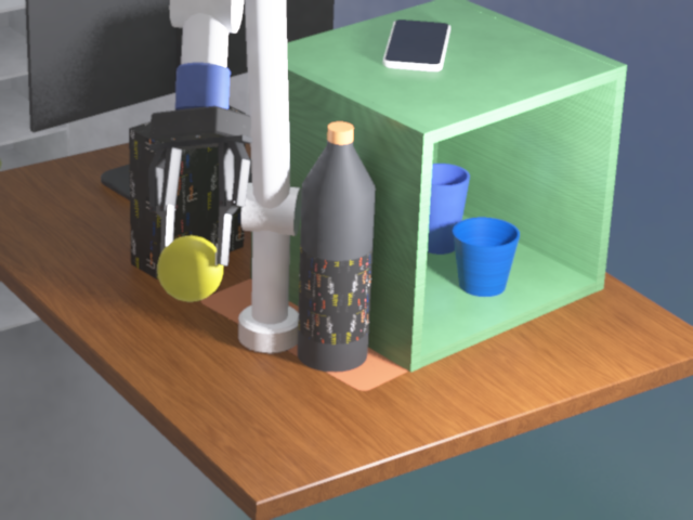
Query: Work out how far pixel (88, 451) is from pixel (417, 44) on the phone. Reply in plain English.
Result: Estimated: 1.55 metres.
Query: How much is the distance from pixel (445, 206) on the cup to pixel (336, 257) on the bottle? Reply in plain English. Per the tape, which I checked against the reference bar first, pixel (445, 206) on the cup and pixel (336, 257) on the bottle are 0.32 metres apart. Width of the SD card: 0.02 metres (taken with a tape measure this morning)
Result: 0.32 metres, going by the figure you gave.
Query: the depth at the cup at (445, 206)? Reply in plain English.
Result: Depth: 2.69 metres.
